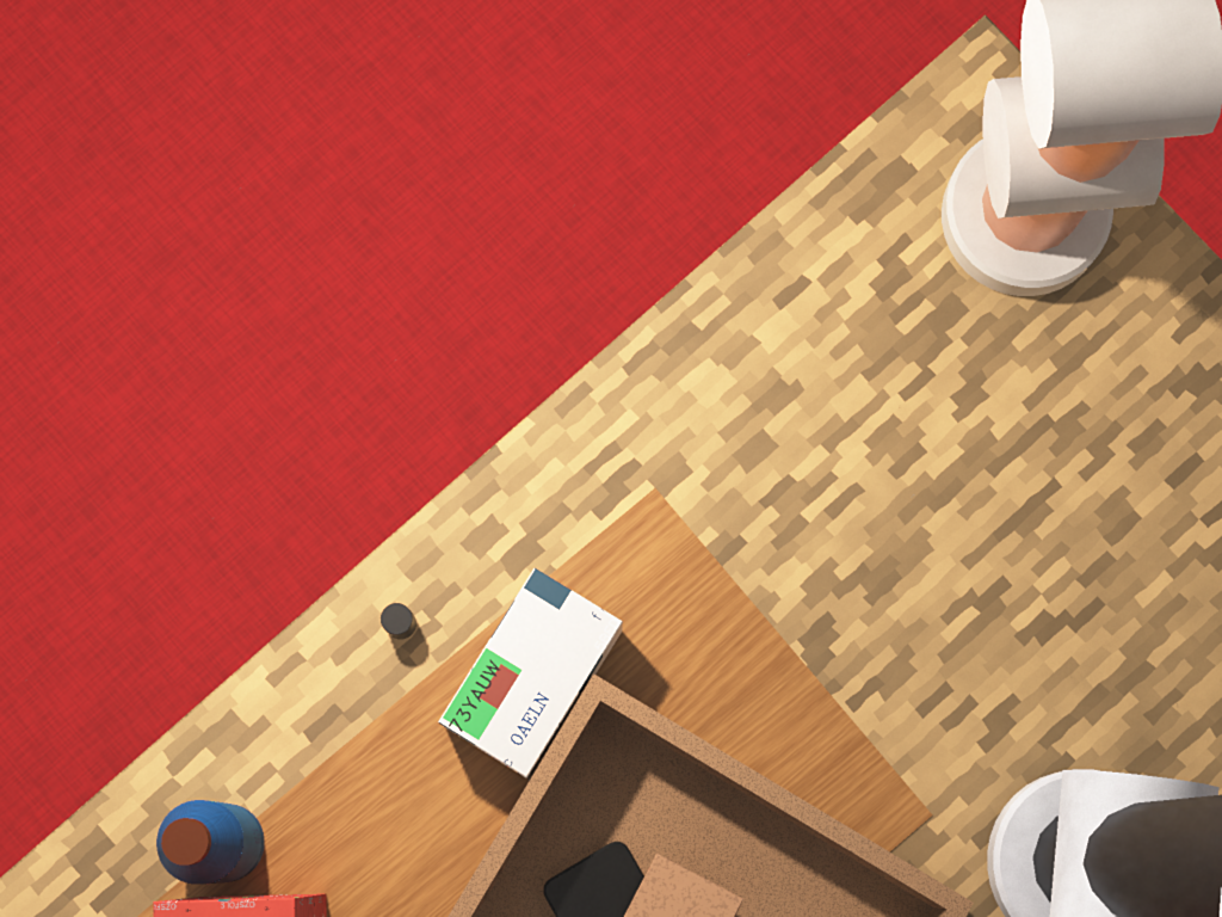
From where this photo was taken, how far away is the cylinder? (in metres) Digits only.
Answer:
1.67
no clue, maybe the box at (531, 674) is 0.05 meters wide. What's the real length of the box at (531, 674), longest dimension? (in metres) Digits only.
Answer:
0.13
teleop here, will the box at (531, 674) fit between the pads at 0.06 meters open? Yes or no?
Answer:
No.
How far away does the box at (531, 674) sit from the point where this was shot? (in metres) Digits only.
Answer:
1.63
